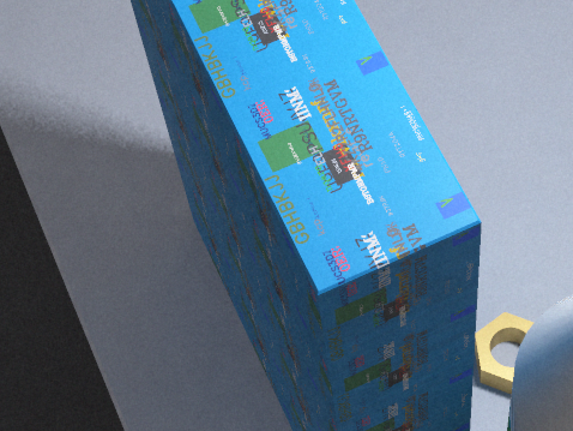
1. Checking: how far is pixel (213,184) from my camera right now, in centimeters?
63.7 cm or so.
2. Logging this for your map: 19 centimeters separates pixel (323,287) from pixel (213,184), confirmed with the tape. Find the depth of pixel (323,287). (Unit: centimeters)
That's 51 cm.
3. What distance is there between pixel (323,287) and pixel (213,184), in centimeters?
19 cm
